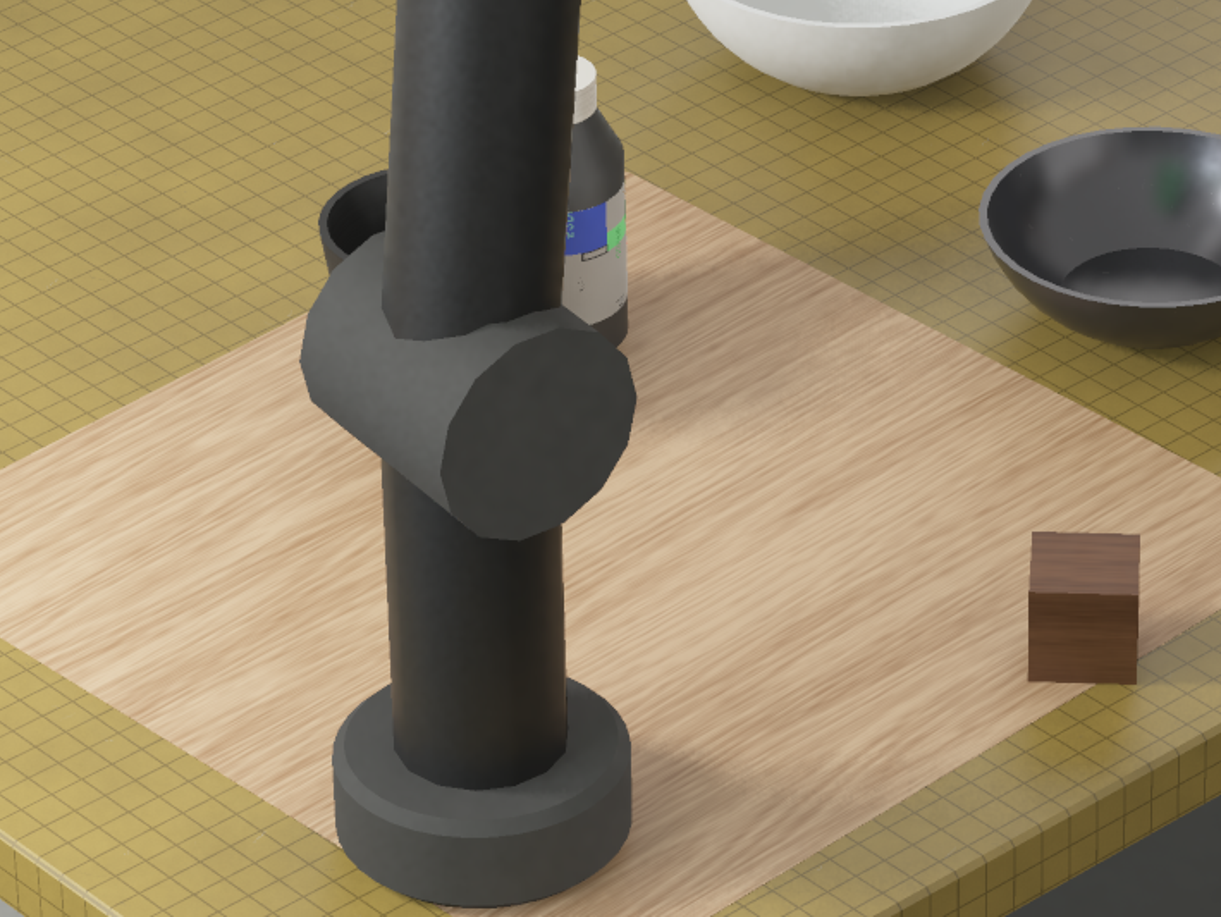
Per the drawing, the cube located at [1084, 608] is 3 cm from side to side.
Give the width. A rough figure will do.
3 cm.
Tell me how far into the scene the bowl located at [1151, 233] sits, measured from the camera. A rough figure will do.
228 cm.
